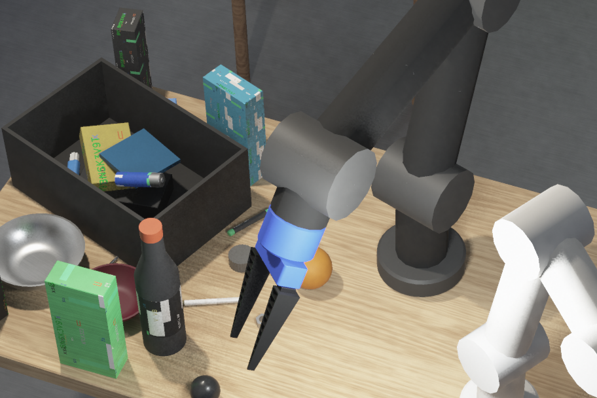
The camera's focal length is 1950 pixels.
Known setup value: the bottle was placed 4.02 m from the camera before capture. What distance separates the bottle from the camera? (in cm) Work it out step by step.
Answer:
Distance from the camera = 402.0 cm (from the question)
No estimate is needed, so the answer is 402.0 cm.
